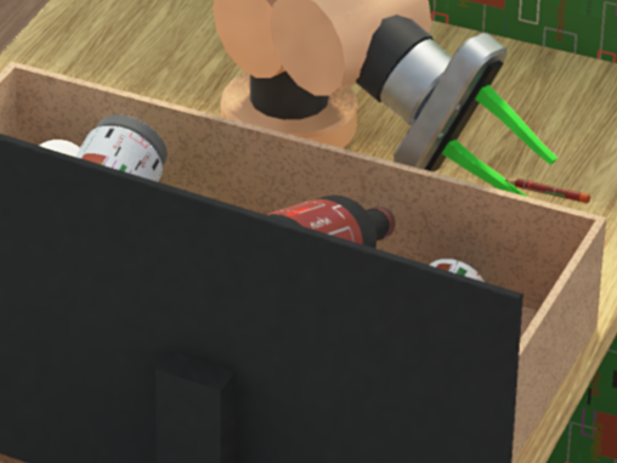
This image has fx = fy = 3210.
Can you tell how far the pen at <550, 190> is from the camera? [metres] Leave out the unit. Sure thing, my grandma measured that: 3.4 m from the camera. 3.4
